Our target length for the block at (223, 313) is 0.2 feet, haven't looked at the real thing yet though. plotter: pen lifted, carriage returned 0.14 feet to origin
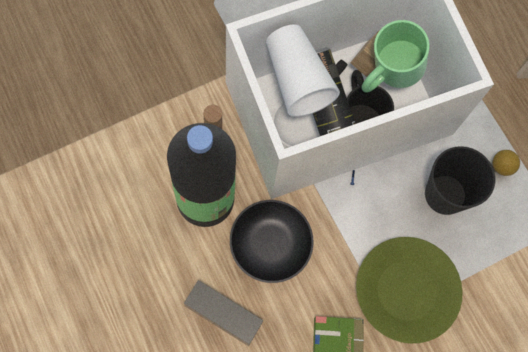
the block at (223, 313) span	0.4 feet
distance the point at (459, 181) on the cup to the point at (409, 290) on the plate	0.6 feet
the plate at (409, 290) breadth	0.5 feet
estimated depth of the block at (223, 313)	4.1 feet
